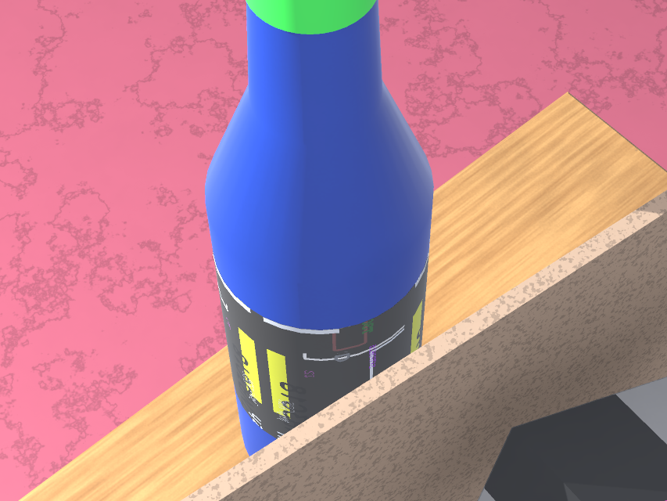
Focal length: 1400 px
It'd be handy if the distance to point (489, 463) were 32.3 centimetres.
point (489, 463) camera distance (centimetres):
37.8
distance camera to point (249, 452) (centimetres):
47.1
